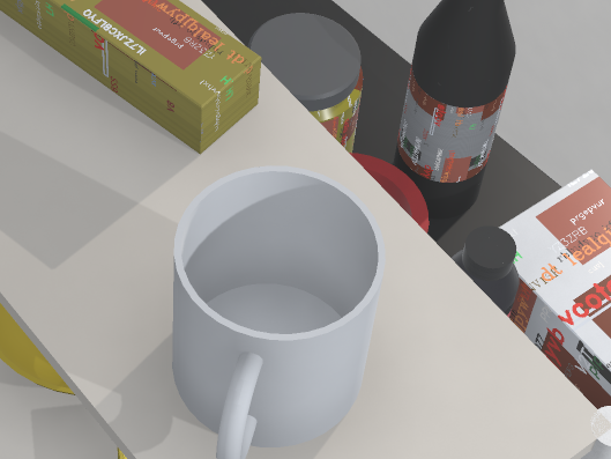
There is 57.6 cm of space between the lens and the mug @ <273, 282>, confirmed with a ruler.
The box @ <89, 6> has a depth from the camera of 61 cm.
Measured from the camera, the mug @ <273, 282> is 57.6 cm away.
